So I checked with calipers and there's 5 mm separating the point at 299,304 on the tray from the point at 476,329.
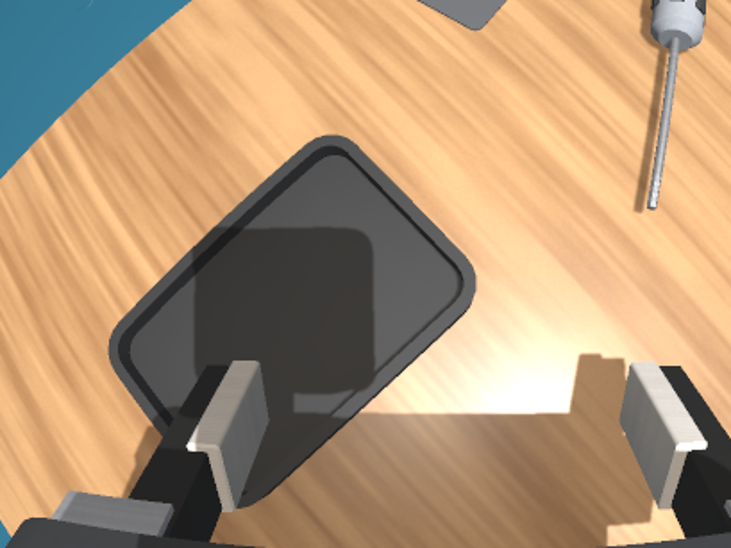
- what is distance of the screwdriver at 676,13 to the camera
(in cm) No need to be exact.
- Approx. 15 cm
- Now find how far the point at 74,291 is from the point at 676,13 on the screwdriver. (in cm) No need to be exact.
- Approx. 21 cm
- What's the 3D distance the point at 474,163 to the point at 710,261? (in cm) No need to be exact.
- Approx. 8 cm
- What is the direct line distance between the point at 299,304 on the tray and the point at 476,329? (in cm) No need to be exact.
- 5 mm can't be right. It looks like about 5 cm.
